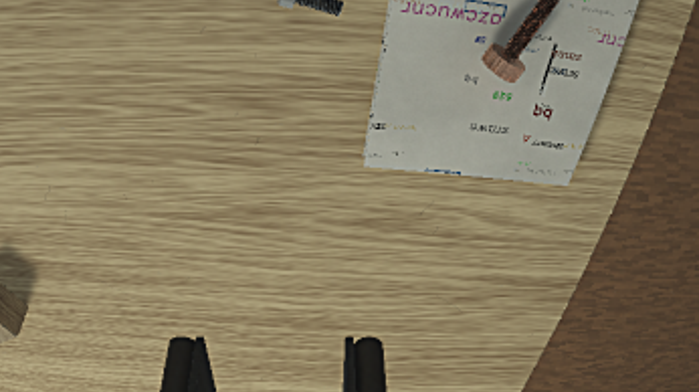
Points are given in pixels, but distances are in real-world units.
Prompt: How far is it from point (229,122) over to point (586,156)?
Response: 24.3 centimetres

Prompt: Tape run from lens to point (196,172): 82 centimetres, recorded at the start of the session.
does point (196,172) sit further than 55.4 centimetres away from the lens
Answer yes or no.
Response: yes

